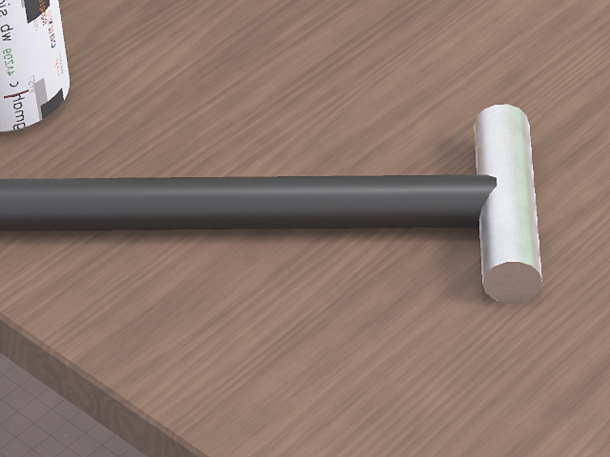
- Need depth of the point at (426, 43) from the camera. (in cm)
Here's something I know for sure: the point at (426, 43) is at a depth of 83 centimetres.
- 83 centimetres
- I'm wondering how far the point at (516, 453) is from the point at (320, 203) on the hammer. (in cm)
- Around 12.2 centimetres
